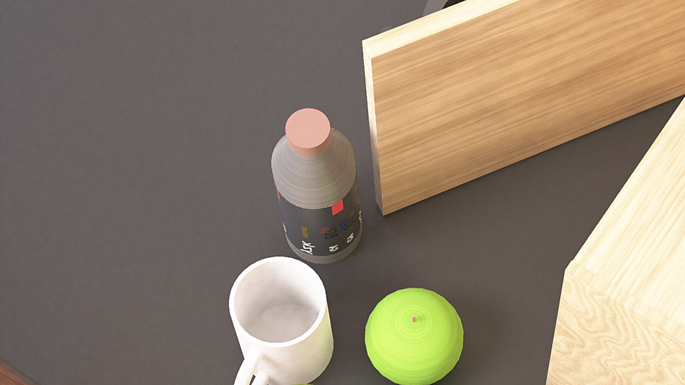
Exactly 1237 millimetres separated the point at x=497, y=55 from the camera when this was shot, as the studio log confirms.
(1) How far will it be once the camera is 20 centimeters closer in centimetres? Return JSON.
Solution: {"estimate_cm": 103.7}
